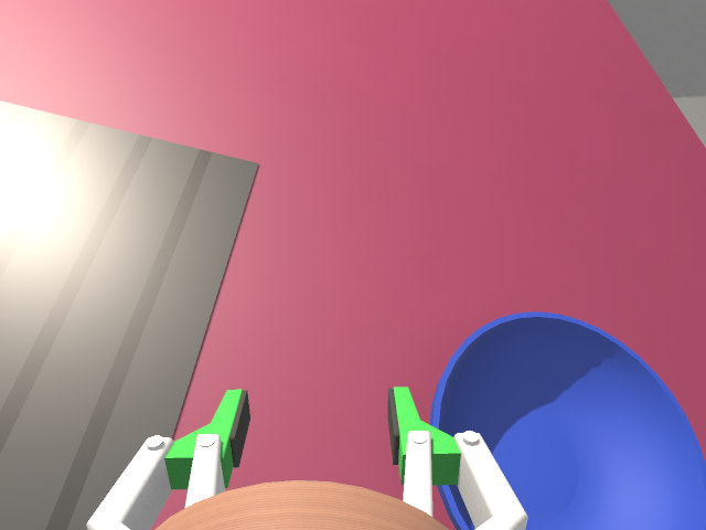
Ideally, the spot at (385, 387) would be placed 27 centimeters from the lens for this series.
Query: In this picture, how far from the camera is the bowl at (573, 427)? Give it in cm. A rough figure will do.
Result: 28 centimeters
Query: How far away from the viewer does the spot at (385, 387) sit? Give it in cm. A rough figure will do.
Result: 28 centimeters
